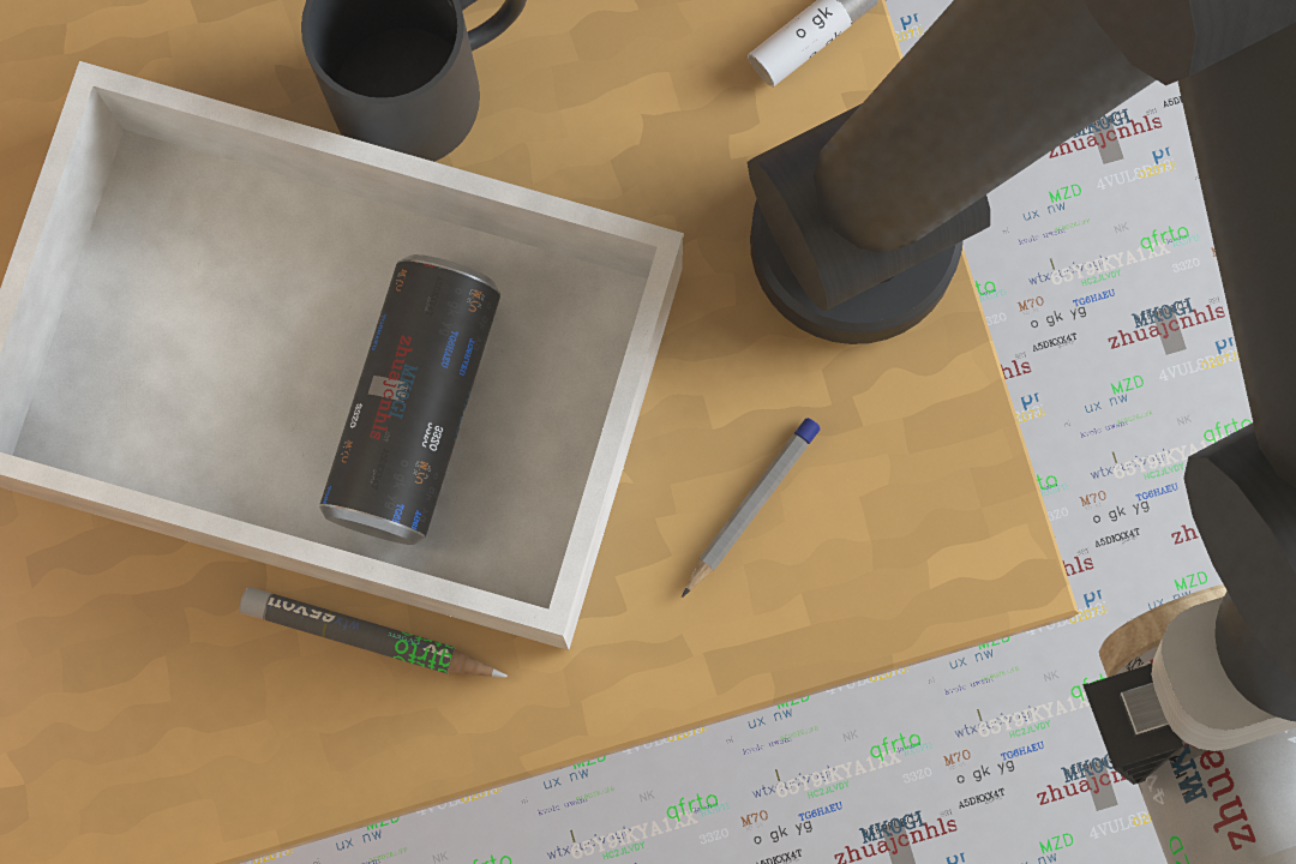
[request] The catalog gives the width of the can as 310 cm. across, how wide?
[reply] That 310 cm doesn't fit this picture. I'd estimate 5 cm.
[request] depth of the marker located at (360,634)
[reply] I'd estimate 124 cm.
